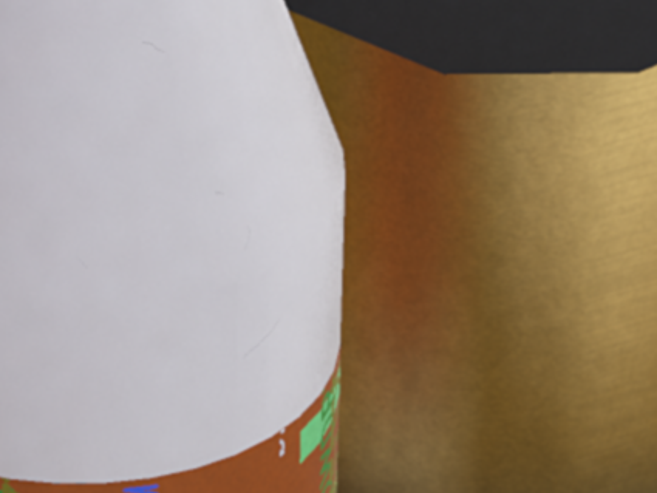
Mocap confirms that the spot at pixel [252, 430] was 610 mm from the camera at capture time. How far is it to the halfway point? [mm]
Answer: 305 mm.
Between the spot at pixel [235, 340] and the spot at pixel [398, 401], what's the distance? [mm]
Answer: Roughly 108 mm.
